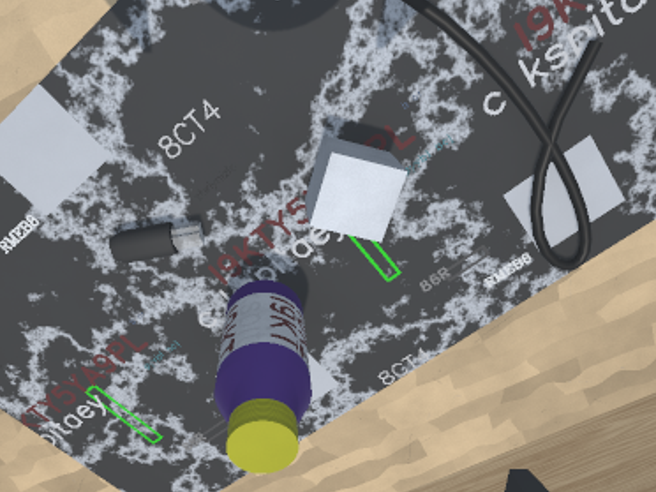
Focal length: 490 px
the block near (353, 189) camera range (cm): 23
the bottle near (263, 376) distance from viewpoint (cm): 21
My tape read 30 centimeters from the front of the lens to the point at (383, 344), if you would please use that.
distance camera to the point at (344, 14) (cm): 22
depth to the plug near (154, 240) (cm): 24
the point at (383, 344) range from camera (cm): 30
